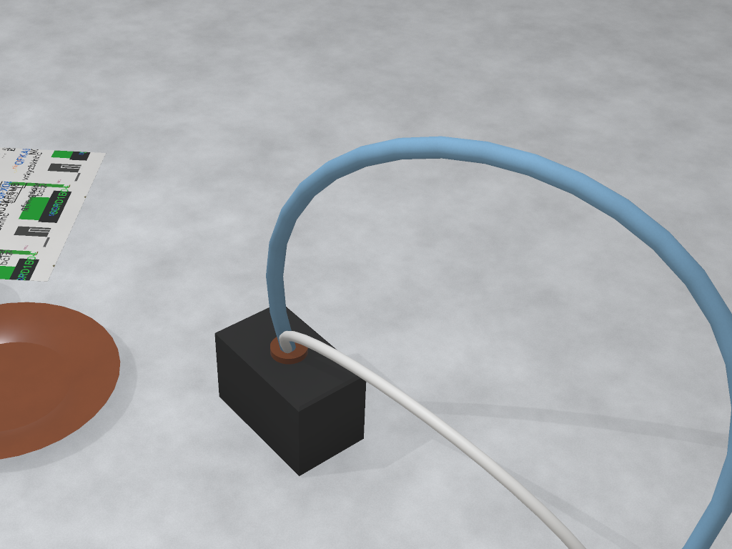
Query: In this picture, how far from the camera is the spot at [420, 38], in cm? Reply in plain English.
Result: It's 132.9cm away.
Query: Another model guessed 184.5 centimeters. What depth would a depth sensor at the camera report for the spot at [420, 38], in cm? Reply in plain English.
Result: The depth is 132.9cm.
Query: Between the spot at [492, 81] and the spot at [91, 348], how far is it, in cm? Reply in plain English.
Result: I get 60.1cm.
